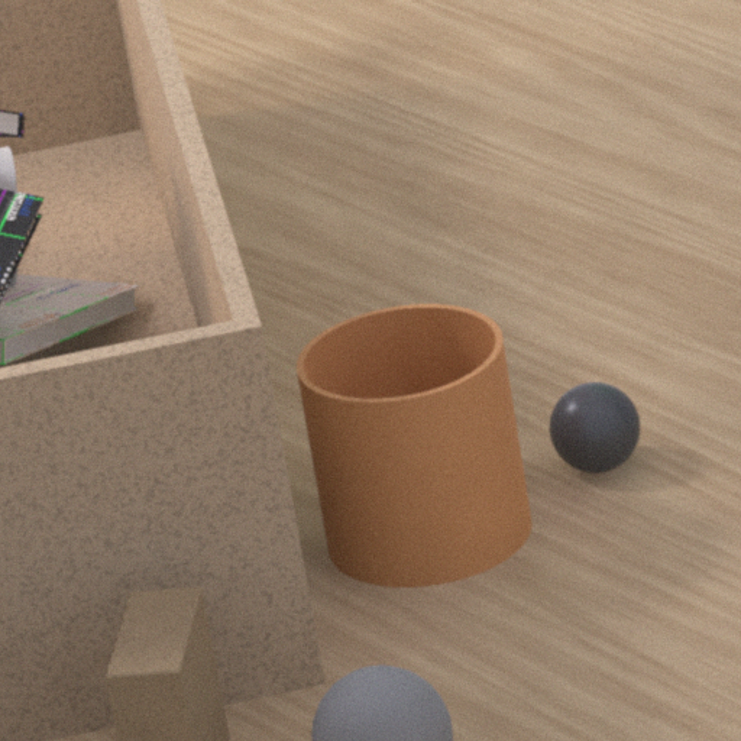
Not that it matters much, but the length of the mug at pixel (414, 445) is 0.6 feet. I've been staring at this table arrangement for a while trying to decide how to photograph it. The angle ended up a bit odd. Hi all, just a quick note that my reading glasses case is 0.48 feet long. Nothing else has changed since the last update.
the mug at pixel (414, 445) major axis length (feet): 0.6
